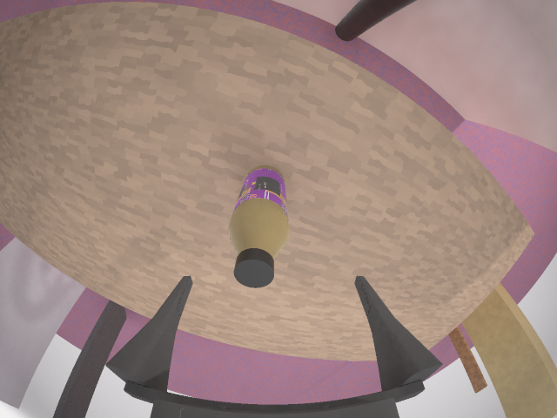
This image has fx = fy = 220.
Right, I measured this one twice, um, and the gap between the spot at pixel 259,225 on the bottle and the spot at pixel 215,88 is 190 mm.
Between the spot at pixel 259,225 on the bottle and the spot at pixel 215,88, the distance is 190 mm.
